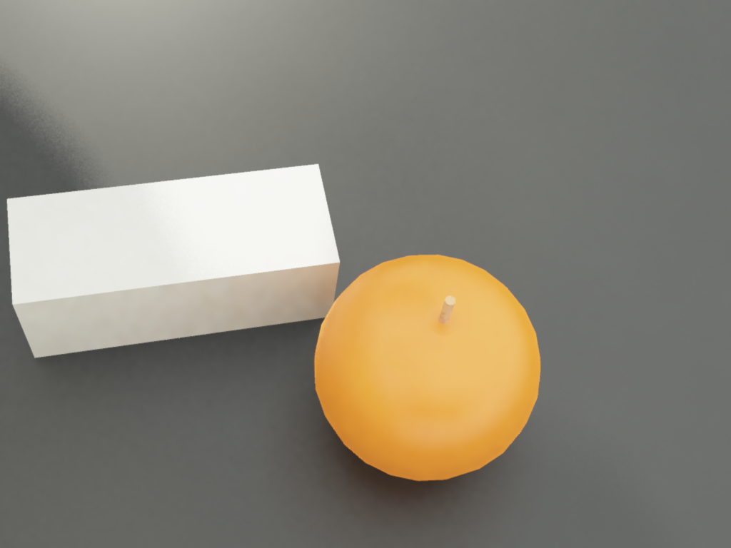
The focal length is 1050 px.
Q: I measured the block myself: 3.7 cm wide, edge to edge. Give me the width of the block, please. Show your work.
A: True size ≈ 3.7 cm (from the question)
Answer: 3.7 cm
